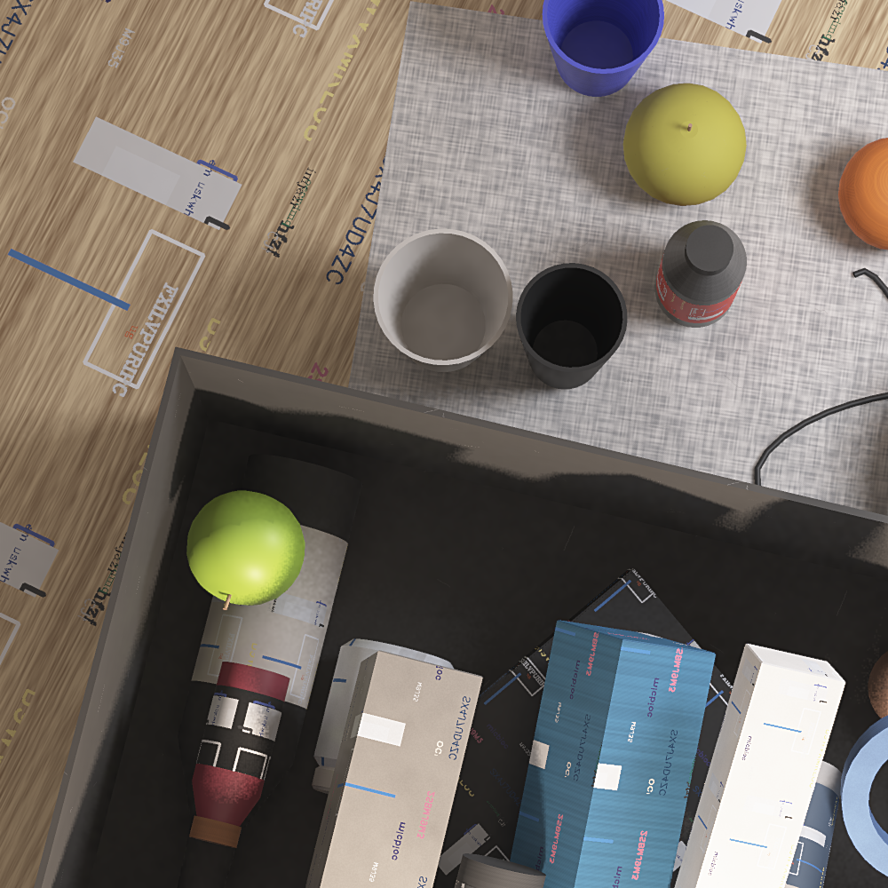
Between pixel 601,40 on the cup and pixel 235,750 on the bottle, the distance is 0.55 m.
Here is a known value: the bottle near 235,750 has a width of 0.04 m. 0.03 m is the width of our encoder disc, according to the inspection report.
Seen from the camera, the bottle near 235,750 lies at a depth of 1.74 m.
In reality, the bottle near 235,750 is 0.04 m wide.
